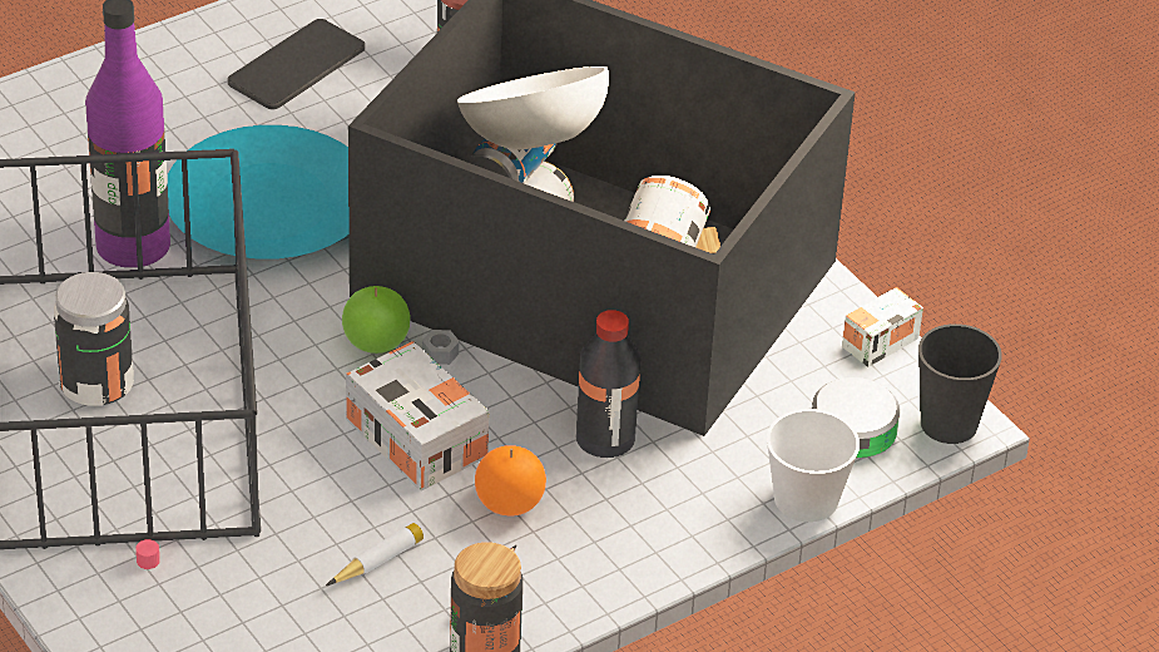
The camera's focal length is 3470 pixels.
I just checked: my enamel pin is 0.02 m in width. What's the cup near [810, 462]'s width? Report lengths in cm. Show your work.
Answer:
Depth ≈ 322.9 cm
Opposite edges: (769, 465), (852, 465)
Apparent size = 852 − 769 = 83 px
Real size = depth × apparent size ÷ focal length = 322.9 × 83 ÷ 3470 = 7.7 cm
